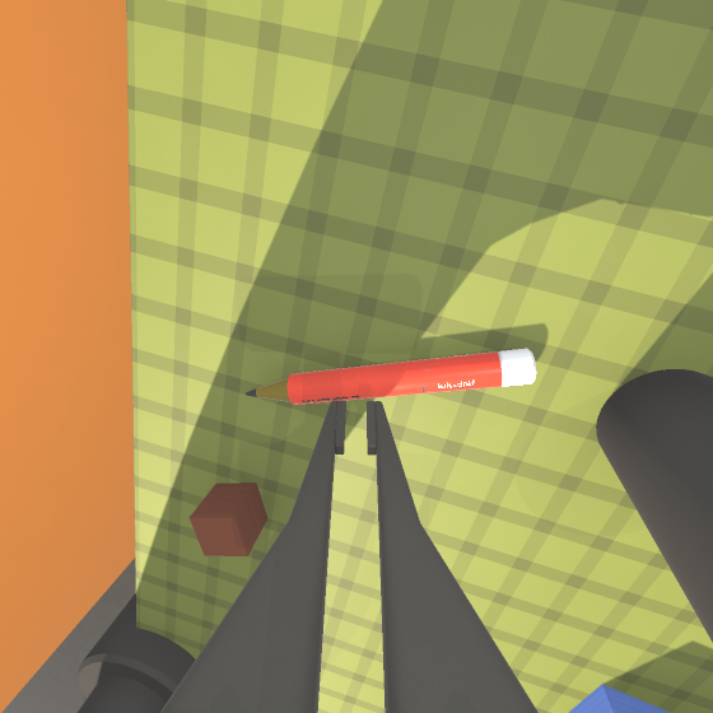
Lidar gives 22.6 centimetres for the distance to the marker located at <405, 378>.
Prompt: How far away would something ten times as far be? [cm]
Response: 226

